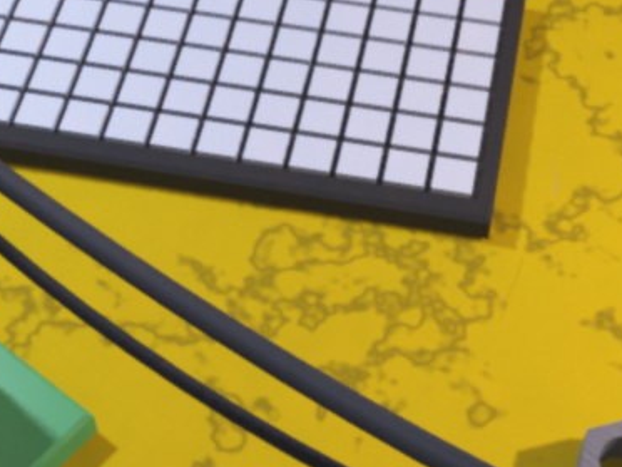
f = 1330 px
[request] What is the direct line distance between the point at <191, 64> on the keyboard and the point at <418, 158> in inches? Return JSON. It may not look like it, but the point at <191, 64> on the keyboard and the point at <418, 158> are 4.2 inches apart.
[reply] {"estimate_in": 4.2}
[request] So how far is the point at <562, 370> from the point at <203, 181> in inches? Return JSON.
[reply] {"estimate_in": 6.3}
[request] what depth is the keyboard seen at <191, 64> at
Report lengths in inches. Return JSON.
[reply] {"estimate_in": 22.3}
